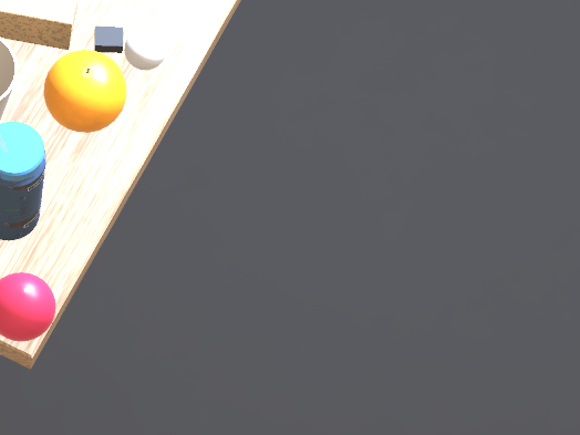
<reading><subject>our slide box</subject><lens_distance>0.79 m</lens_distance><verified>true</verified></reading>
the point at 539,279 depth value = 4.3 m
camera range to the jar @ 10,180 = 3.2 m
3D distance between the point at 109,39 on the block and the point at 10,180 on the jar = 0.3 m
